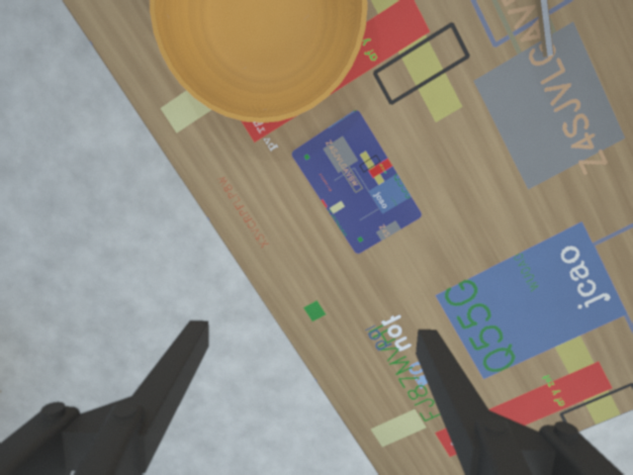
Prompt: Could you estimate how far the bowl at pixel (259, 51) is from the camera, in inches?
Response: 12

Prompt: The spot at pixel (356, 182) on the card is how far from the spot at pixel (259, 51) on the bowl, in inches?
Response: 4.1

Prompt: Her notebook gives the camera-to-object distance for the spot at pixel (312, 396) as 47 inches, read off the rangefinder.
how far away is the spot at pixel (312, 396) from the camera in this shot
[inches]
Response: 47

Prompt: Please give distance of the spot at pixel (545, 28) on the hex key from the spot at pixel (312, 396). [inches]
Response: 41.7

